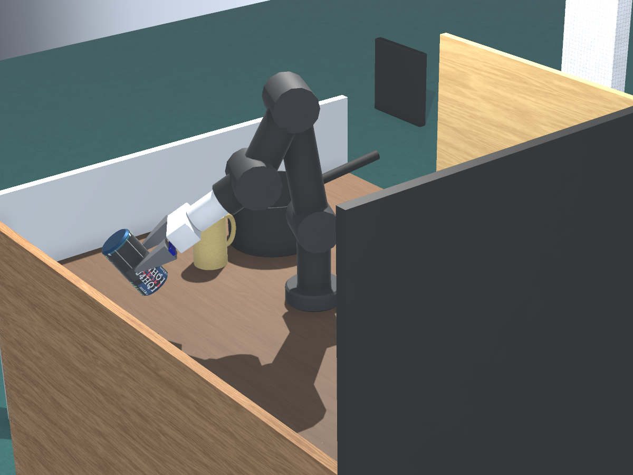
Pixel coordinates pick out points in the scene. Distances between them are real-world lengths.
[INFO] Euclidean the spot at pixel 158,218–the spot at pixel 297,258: 0.5 meters
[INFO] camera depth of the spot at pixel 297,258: 2.7 meters
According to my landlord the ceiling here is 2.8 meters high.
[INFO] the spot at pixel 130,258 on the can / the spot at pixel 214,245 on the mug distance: 0.3 meters
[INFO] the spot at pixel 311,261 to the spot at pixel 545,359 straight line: 0.6 meters
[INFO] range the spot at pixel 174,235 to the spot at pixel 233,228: 0.4 meters
